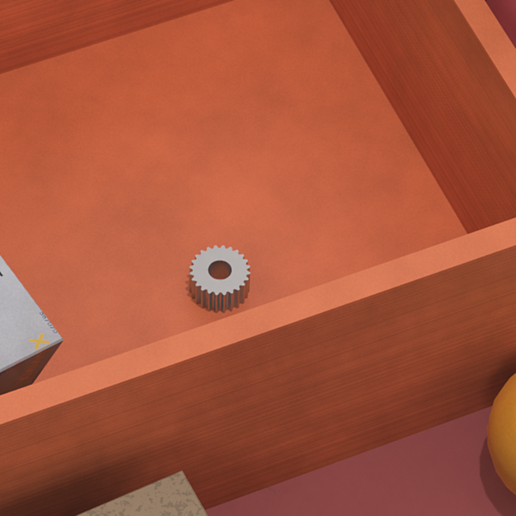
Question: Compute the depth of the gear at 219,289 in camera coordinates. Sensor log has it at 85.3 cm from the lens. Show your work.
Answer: Depth ~ 85.3 cm (your figure)
No estimate is needed, so the answer is 85.3 cm.
